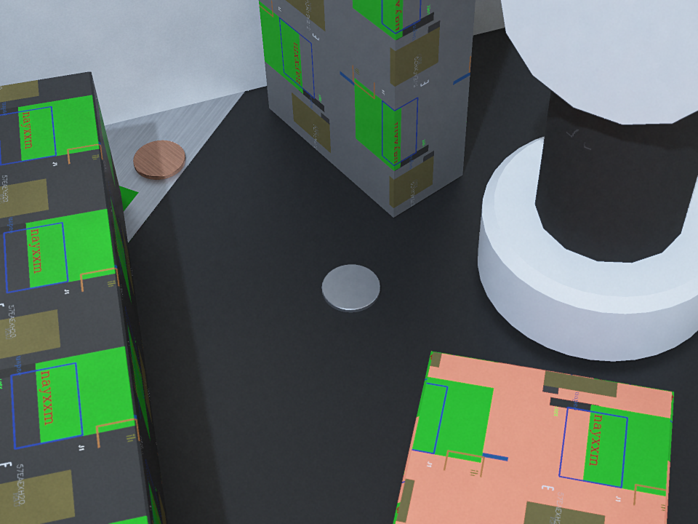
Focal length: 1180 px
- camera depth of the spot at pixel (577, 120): 14 in
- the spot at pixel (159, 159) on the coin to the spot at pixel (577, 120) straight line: 8 in
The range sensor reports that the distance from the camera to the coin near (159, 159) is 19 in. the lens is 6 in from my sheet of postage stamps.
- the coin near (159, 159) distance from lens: 19 in
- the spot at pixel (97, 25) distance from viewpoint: 18 in
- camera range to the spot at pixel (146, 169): 19 in
